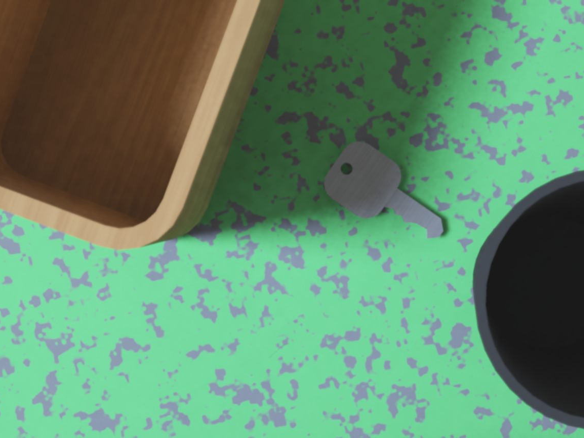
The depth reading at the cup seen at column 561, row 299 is 0.397 metres.
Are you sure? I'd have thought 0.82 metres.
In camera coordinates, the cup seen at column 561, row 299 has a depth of 0.397 metres.
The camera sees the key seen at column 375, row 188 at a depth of 0.398 metres.
